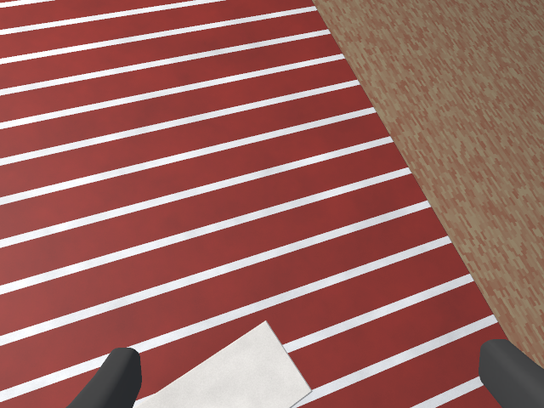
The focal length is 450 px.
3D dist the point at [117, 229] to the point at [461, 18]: 190.6 centimeters
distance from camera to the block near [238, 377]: 29.4 centimeters
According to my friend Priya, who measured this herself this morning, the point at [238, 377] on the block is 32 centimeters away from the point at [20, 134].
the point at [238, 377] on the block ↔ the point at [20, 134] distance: 32 centimeters
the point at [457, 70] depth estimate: 174.6 centimeters
